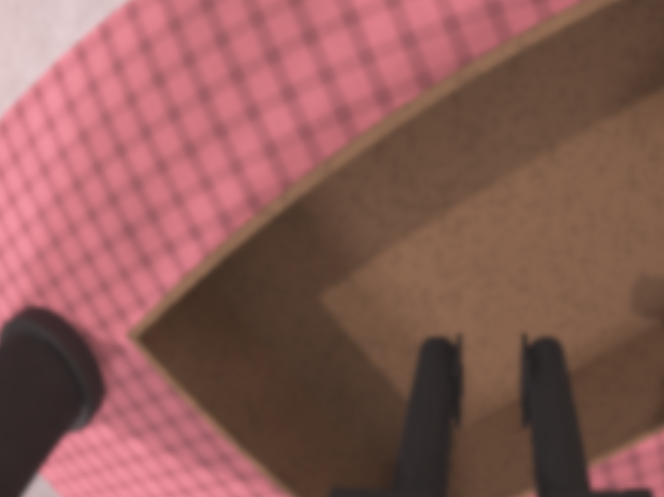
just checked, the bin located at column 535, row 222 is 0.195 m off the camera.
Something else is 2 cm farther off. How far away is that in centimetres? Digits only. 21.5
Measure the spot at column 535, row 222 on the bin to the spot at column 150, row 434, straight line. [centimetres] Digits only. 25.4
